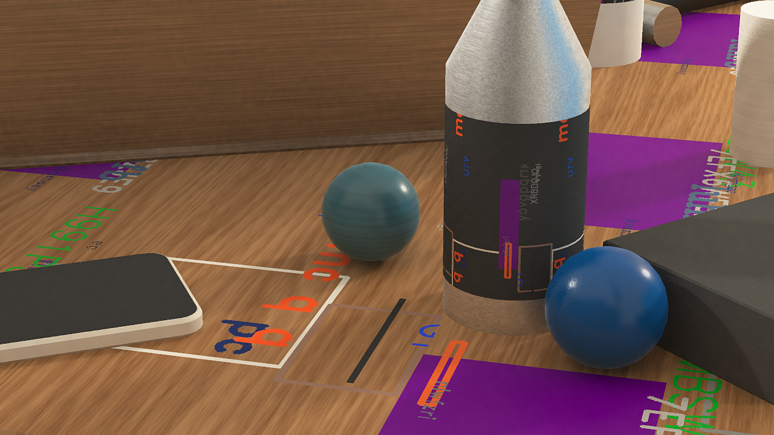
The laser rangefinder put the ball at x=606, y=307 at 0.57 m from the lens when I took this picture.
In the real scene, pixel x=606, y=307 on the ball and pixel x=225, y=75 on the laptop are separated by 0.29 m, point to point.
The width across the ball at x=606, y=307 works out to 0.04 m.
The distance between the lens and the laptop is 0.79 m.
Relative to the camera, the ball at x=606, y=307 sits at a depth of 0.57 m.
